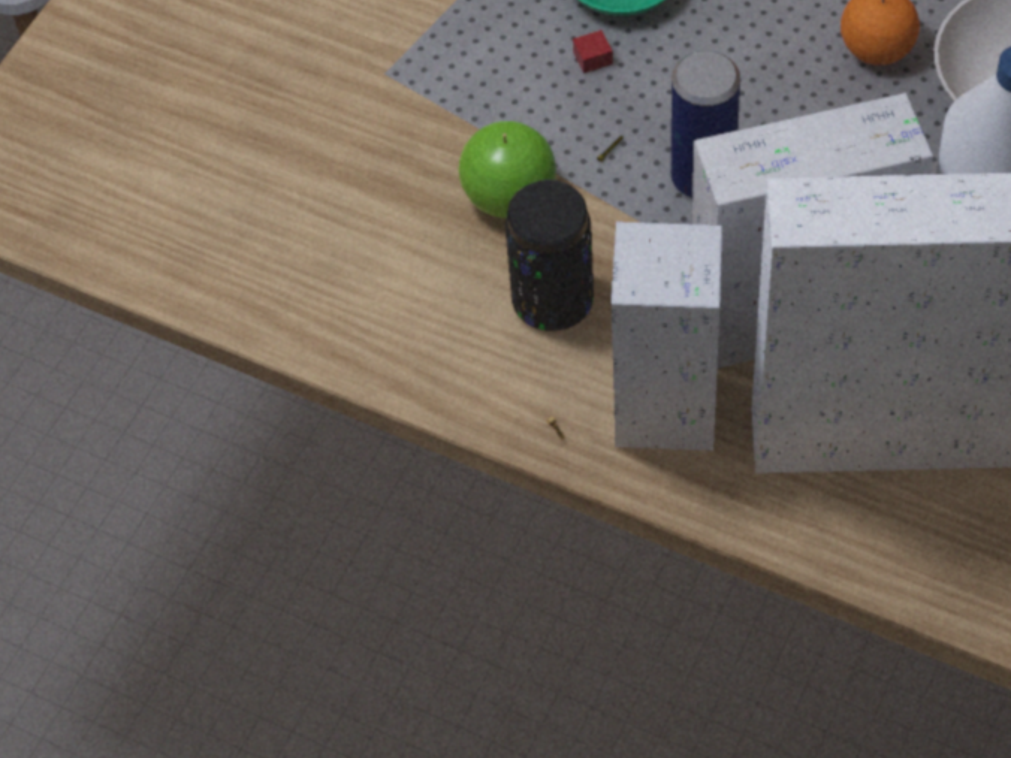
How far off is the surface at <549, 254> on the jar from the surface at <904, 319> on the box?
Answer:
29 cm.
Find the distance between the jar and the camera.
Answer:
178 cm.
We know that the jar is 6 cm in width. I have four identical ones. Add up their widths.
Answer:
24 cm.
